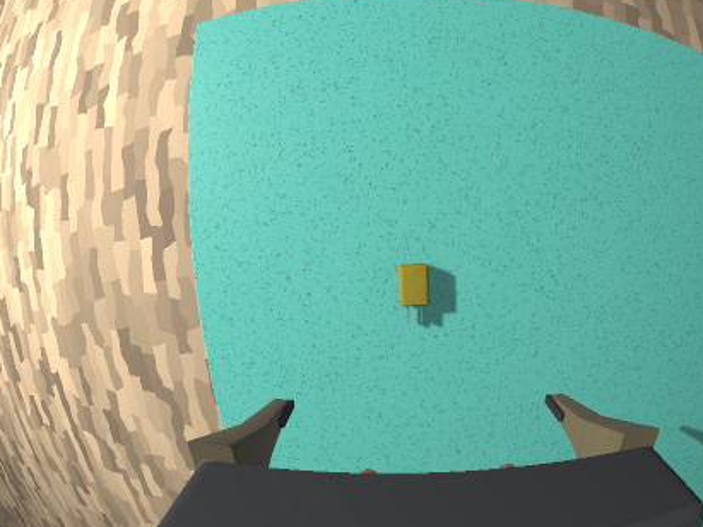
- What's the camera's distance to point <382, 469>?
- Looks like 37.6 cm.
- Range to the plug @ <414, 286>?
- The camera is 32.9 cm from the plug @ <414, 286>.
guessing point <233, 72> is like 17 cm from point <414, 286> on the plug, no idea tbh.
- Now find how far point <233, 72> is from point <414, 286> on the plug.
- Roughly 29.5 cm in a straight line.
